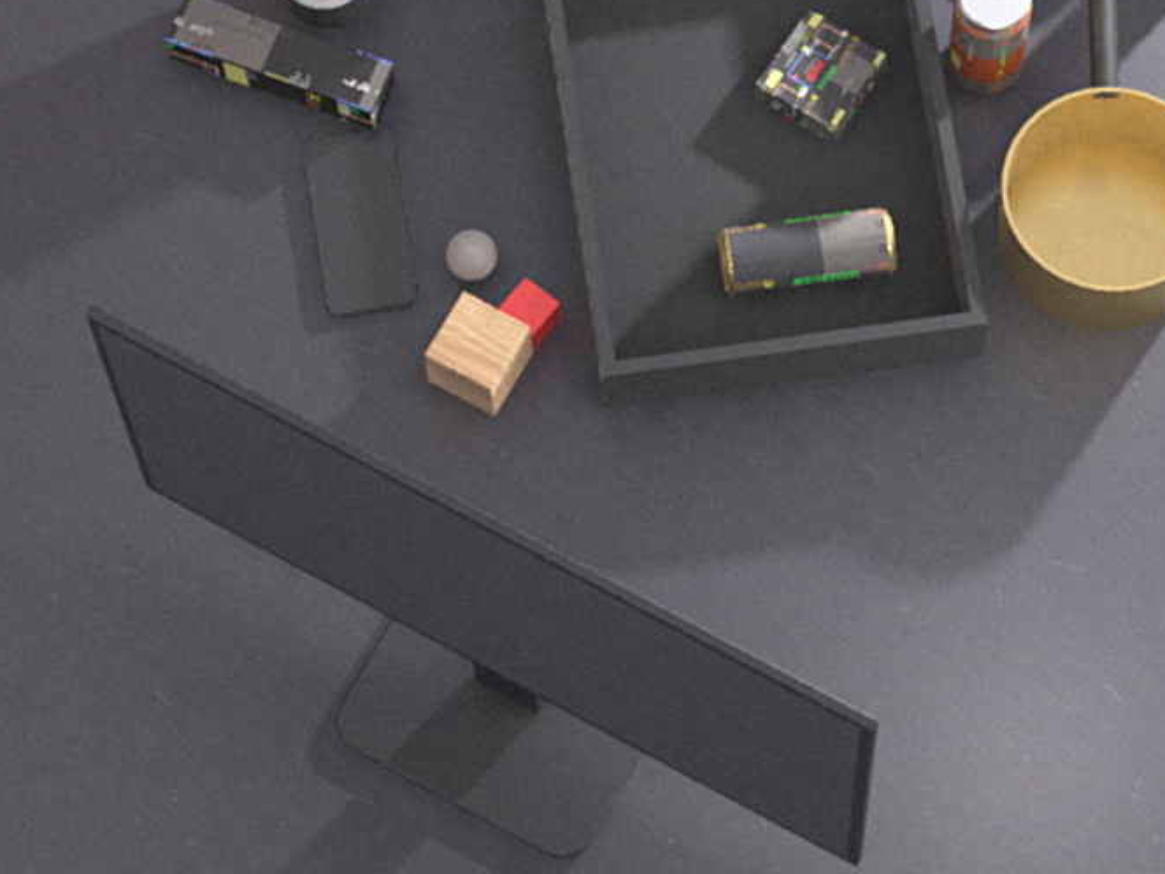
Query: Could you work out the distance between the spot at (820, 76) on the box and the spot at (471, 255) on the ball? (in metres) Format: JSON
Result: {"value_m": 0.32}
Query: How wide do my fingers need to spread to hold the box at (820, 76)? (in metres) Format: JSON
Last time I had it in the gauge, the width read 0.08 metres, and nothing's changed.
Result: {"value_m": 0.08}
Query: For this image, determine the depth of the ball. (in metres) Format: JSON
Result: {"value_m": 3.86}
